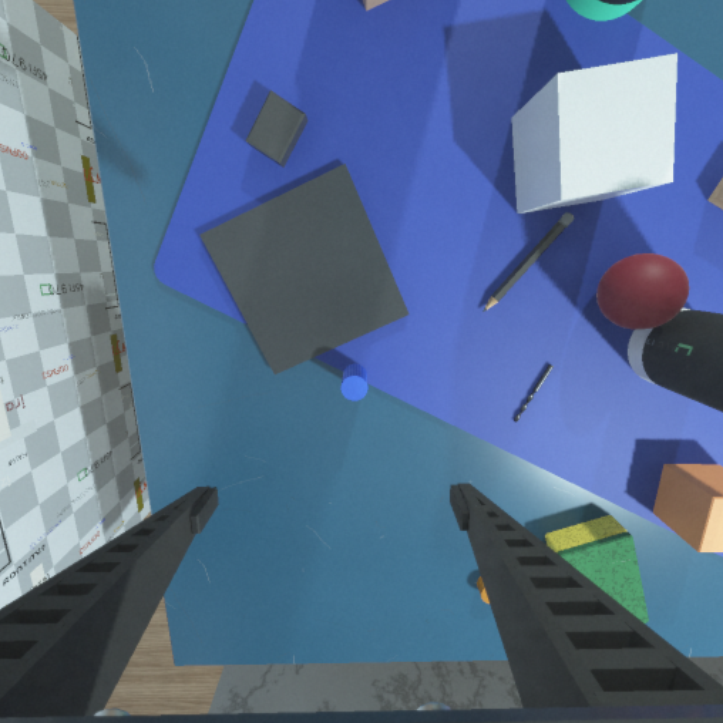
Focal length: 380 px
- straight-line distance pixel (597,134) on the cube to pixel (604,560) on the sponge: 303 millimeters.
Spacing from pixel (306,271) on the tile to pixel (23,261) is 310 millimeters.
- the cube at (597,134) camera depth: 188 millimeters.
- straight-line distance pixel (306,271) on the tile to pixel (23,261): 310 millimeters.
